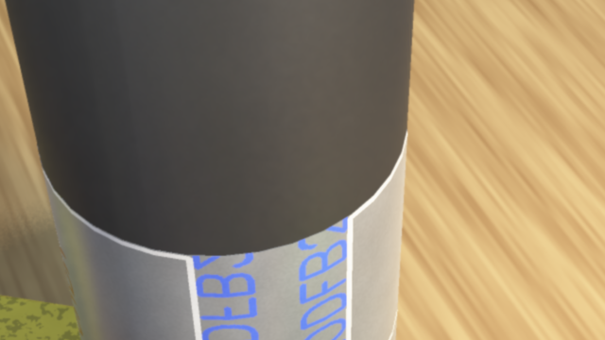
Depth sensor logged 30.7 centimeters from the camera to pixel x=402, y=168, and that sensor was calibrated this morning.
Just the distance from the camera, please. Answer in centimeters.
30.7 centimeters
